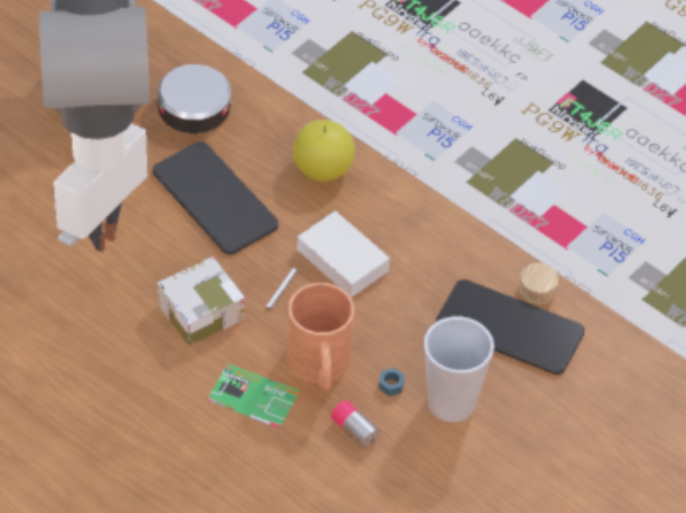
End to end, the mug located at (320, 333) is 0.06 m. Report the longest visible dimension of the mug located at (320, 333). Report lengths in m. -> The overall length of the mug located at (320, 333) works out to 0.06 m.
